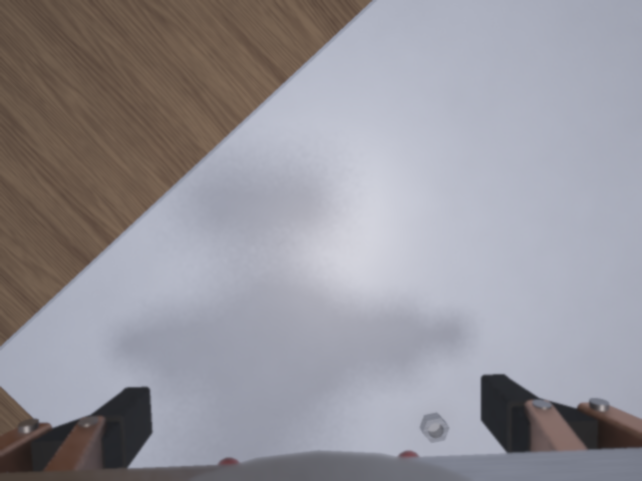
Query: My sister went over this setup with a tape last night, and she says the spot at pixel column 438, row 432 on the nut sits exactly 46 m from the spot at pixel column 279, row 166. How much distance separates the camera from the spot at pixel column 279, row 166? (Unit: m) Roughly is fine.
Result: 0.22 m
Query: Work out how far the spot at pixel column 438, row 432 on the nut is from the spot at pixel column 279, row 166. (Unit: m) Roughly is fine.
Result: Roughly 0.17 m. The 46 m figure must have the wrong number or unit.
